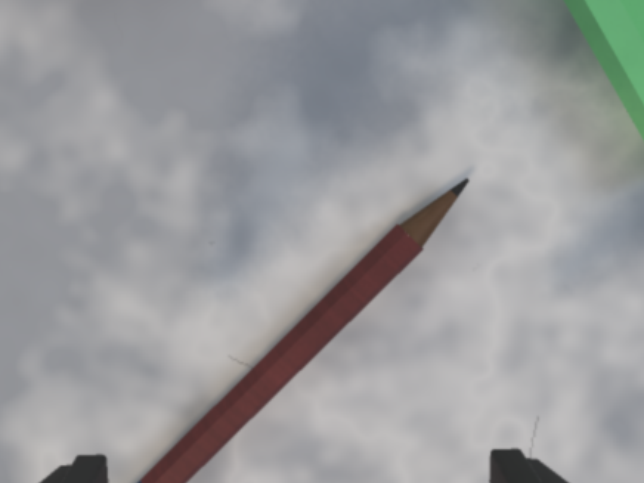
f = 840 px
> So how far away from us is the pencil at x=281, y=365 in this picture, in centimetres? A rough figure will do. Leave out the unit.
19
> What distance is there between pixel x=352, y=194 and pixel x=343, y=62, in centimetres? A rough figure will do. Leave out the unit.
3
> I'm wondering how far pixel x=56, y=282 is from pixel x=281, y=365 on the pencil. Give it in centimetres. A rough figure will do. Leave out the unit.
5
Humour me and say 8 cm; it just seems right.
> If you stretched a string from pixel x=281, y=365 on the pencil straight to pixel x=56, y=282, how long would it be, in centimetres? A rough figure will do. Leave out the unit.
5
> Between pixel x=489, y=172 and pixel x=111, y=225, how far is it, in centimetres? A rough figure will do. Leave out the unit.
9
